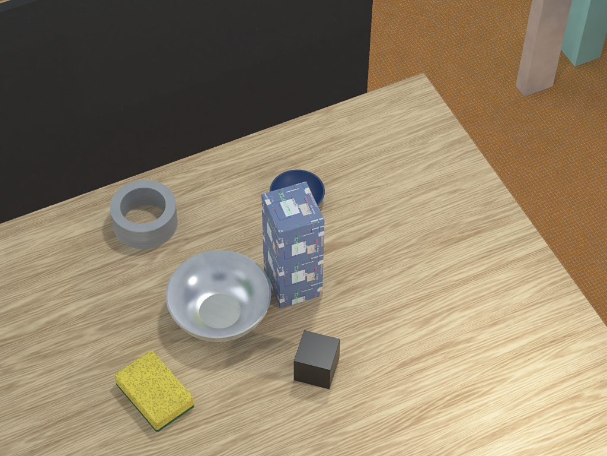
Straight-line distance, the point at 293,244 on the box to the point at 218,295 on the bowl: 0.2 meters.
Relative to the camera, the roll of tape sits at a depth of 2.28 meters.
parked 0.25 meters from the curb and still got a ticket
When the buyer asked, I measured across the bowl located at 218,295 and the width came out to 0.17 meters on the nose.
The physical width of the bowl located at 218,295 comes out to 0.17 meters.
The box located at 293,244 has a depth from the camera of 2.09 meters.
